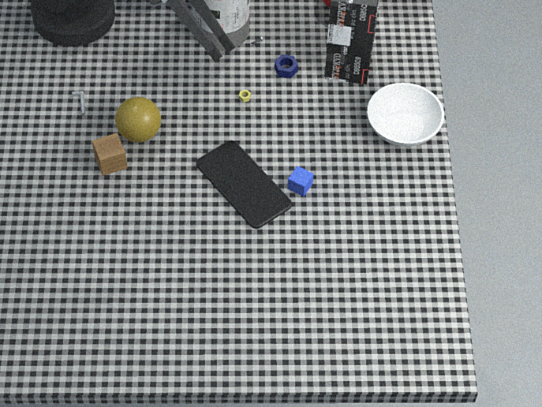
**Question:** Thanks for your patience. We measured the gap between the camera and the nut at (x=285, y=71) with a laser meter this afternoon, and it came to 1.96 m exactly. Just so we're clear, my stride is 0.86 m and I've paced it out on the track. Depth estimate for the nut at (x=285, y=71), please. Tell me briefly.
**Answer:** It's 1.96 m.

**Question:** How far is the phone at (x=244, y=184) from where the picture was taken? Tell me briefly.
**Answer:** It's 1.85 m away.

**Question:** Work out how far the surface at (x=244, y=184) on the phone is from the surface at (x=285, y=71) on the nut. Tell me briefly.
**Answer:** Straight line: 0.21 m.

